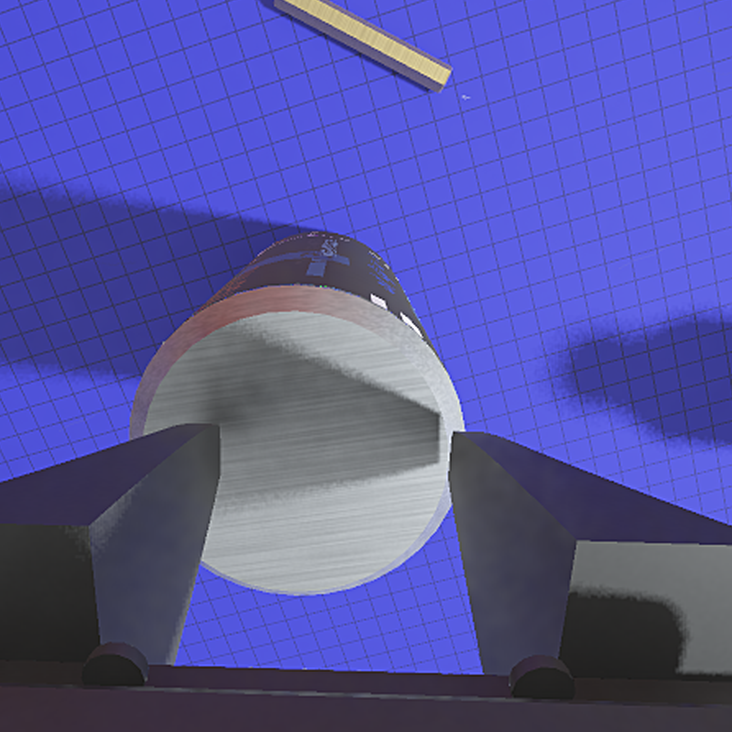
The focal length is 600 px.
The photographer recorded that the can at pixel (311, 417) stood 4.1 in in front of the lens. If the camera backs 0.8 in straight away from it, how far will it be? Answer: 4.9 in
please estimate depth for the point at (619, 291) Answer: 8.5 in
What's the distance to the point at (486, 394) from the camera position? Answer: 8.9 in
